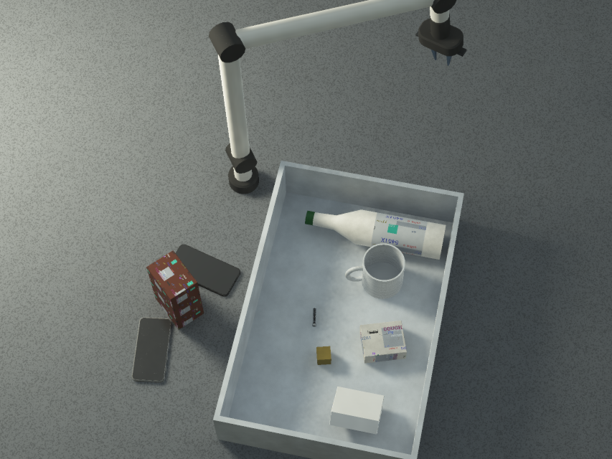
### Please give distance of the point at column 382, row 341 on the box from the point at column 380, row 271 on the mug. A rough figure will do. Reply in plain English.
About 0.2 m, straight-line.

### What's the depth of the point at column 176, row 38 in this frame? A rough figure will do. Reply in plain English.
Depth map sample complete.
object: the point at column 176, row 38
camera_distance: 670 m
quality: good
I think there's been a mix-up: it looks like 2.9 m, not 670 m.

